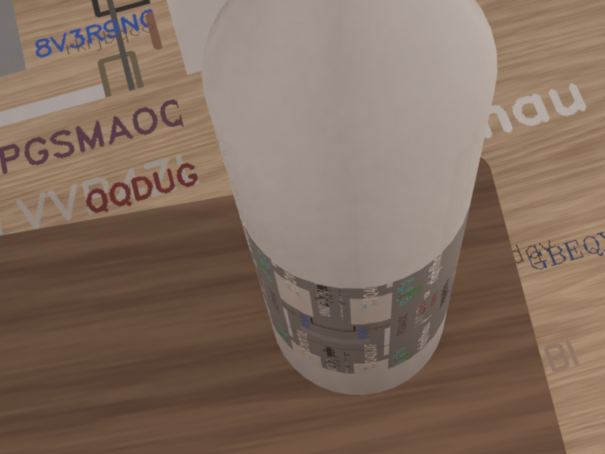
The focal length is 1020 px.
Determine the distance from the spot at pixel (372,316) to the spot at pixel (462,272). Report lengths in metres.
0.145 m
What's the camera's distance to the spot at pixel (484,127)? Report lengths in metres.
0.304 m
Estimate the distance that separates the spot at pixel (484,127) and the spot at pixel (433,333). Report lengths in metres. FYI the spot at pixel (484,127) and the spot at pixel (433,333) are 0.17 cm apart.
I think there's been a mix-up: it looks like 0.174 m, not 0.17 cm.
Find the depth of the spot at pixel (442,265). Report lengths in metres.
0.377 m
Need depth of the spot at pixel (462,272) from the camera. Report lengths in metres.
0.521 m
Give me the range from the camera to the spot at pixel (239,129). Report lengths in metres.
0.288 m
